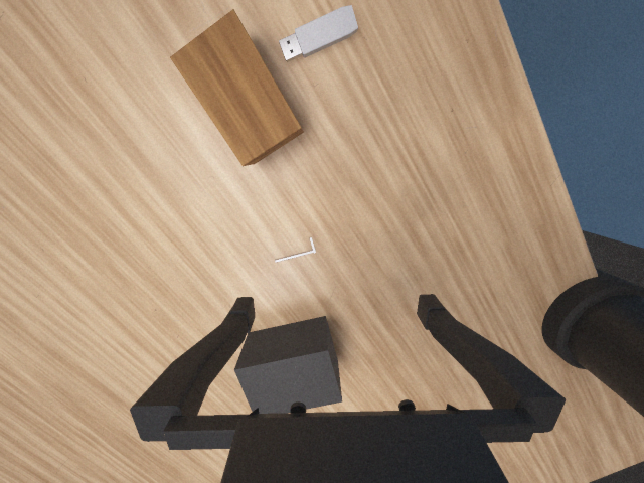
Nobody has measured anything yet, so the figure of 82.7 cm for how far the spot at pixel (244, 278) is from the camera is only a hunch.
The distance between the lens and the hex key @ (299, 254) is 22.3 cm.
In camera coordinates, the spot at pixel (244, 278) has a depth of 23.1 cm.
